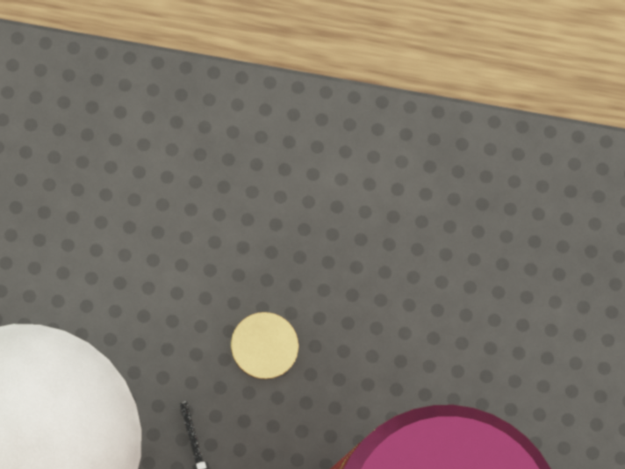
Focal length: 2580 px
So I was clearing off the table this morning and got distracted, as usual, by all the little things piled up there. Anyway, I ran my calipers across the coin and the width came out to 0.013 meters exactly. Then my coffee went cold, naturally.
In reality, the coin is 0.013 meters wide.
